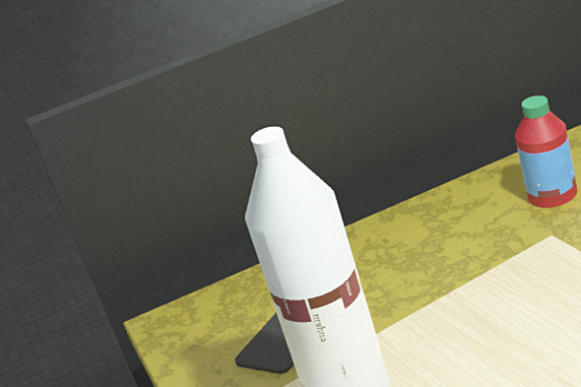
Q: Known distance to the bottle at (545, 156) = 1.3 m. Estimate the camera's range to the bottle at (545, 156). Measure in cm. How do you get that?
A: Distance from the camera = 130.0 cm (as stated)
There's nothing to calculate: the depth is 130.0 cm.
